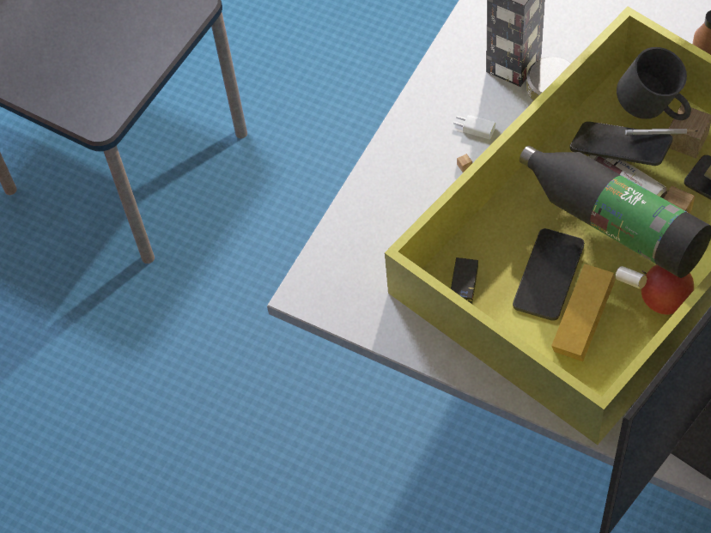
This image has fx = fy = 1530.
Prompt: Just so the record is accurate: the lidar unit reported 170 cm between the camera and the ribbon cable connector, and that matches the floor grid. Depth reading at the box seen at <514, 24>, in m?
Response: The camera is 2.42 metres from the box seen at <514, 24>.

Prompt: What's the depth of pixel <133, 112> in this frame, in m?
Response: Around 3 metres.

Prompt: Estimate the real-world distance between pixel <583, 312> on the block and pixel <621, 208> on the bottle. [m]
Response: Looks like 0.16 metres.

